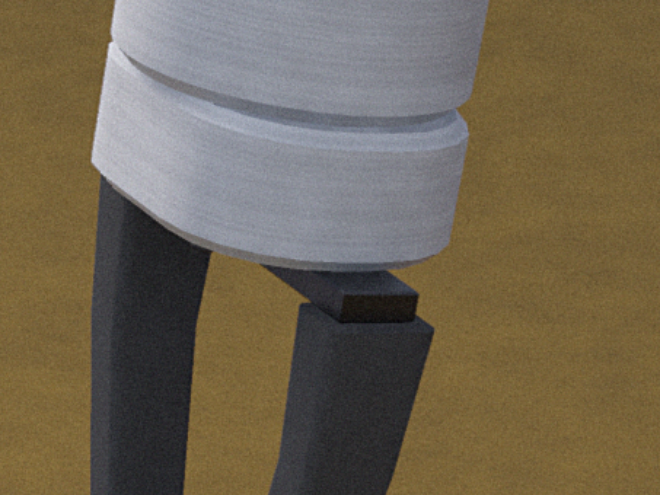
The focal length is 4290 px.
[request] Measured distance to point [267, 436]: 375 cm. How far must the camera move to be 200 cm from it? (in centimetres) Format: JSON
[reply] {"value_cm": 175}
